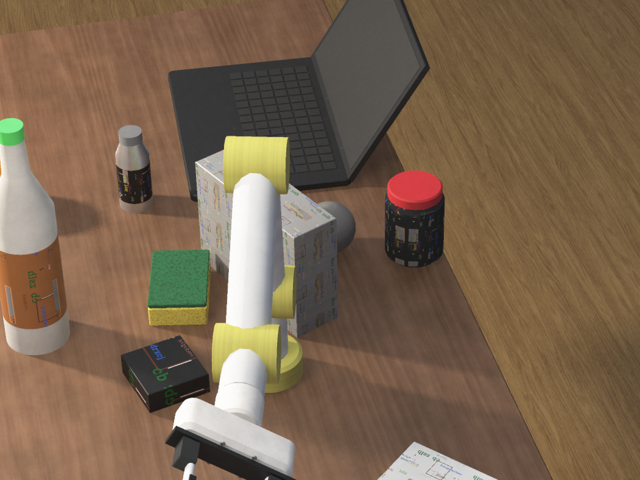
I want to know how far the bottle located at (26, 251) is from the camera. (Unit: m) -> About 2.19 m.
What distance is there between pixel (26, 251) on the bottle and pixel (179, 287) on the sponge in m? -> roughly 0.22 m
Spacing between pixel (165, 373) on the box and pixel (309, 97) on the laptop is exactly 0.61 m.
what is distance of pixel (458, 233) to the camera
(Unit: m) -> The camera is 3.82 m from pixel (458, 233).
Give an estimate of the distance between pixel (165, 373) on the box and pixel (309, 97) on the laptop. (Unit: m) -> Straight line: 0.61 m.
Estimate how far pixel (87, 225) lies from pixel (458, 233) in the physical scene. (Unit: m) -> Straight line: 1.52 m.
